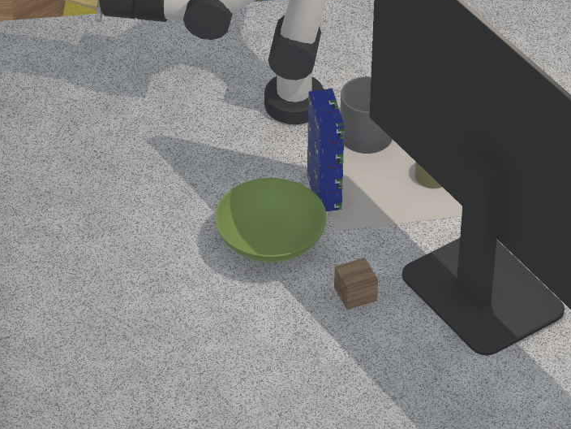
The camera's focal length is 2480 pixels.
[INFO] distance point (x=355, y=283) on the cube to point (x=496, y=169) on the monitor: 30 centimeters
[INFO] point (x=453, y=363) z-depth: 370 centimeters
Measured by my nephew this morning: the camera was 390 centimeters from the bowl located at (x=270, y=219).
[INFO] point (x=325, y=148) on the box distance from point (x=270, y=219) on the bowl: 16 centimeters
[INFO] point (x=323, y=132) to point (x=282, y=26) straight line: 25 centimeters
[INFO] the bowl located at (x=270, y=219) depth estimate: 390 centimeters
